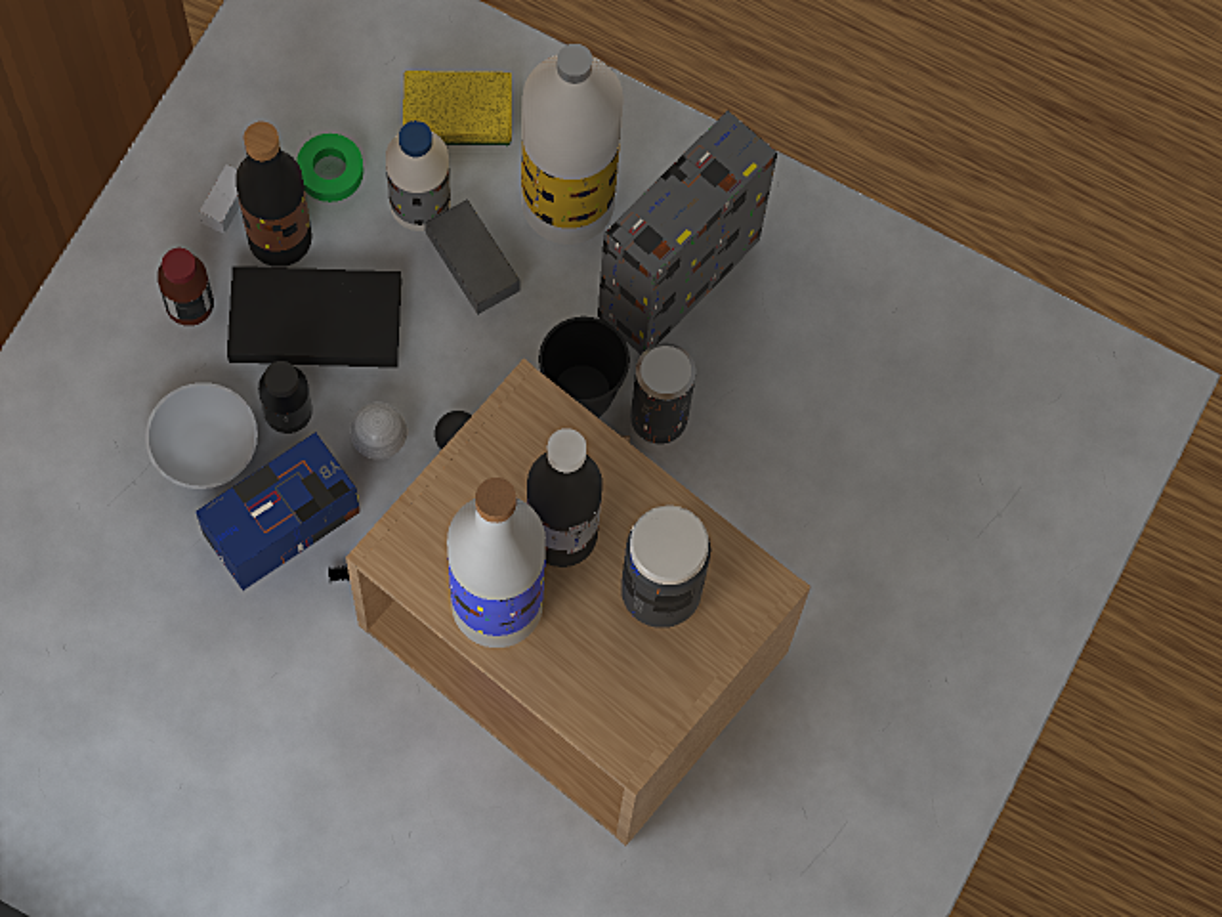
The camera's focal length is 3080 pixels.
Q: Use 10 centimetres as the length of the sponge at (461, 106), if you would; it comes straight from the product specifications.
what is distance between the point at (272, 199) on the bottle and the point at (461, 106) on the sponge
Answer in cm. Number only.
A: 25
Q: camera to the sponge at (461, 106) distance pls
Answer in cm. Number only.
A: 288
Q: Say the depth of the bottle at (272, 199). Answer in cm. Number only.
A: 271
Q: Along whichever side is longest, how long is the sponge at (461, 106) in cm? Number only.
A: 10
